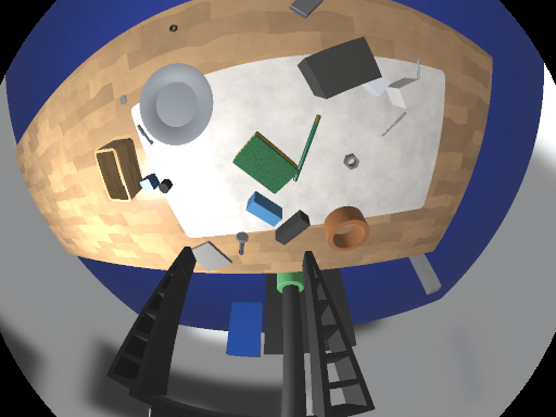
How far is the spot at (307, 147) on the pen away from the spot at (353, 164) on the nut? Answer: 97mm
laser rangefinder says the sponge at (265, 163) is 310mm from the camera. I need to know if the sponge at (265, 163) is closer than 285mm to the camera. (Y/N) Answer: N
